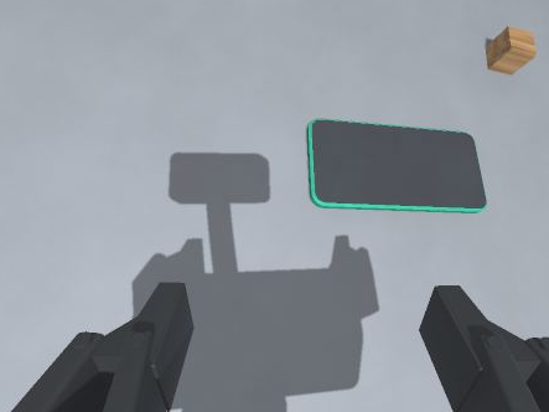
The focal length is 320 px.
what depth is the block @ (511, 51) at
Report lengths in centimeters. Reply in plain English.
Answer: 27.5 centimetres from the camera.
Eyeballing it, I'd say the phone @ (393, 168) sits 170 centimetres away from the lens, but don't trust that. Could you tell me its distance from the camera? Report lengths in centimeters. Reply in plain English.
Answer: Maybe 23.8 centimetres.
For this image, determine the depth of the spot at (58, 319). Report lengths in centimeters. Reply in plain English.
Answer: Roughly 18 centimetres from the viewpoint.
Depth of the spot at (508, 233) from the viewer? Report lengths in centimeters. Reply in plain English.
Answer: 24.9 centimetres from the camera.
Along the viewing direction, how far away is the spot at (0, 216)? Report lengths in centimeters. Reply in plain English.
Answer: 19.1 centimetres from the camera.
